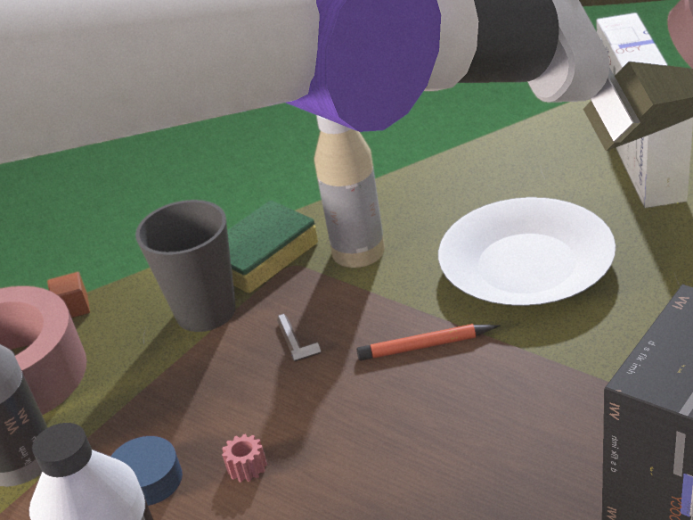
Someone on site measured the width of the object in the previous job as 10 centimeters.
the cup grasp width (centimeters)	6.2
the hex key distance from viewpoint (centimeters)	90.6
